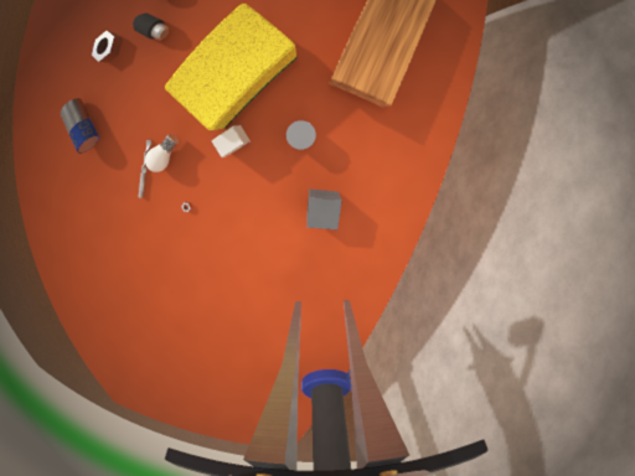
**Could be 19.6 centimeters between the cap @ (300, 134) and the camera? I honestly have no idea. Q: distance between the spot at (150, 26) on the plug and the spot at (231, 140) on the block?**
15.6 centimeters.

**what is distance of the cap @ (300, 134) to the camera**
19.7 centimeters.

